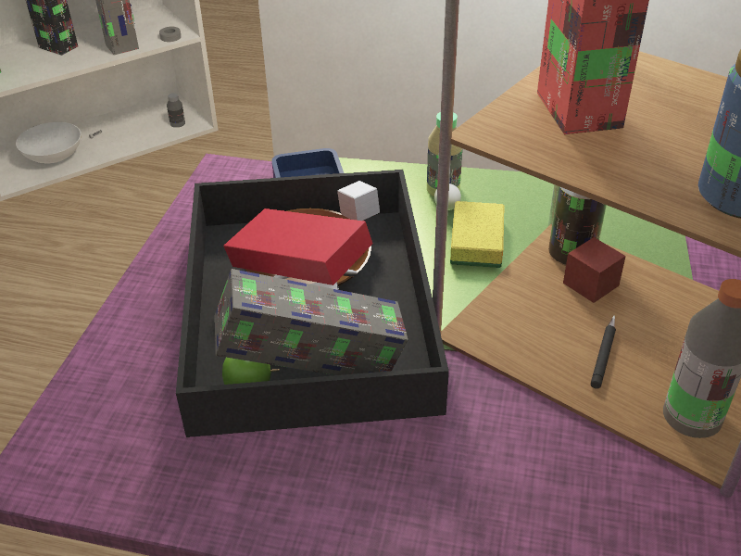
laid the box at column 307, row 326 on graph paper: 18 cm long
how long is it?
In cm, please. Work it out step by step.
Physical size = 18.0 cm, as given
So the length is 18.0 cm.
